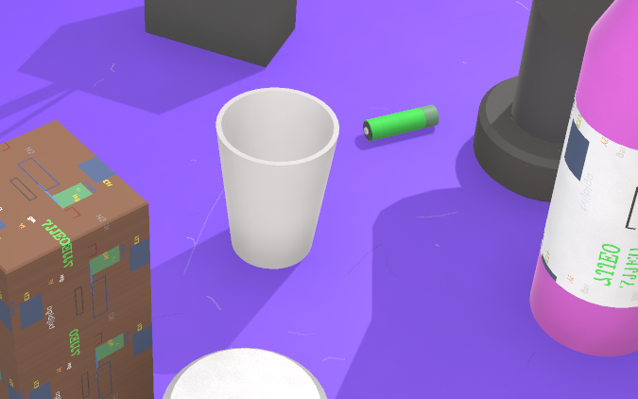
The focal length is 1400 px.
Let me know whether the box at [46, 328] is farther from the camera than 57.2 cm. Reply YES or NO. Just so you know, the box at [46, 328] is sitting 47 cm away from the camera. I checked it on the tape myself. NO
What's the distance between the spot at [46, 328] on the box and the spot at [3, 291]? Approximately 2.6 cm
